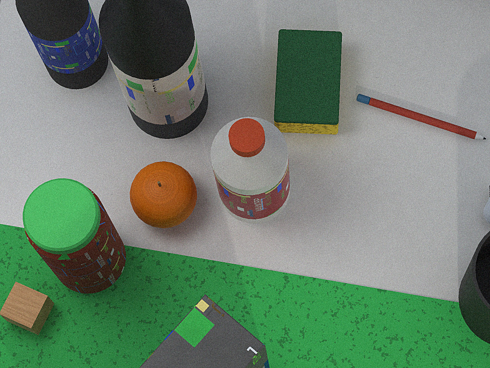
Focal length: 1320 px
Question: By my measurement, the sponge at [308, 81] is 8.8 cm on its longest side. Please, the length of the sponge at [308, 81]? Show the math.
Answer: Physical size ≈ 8.8 cm (from the question)
No estimate is needed, so the answer is 8.8 cm.
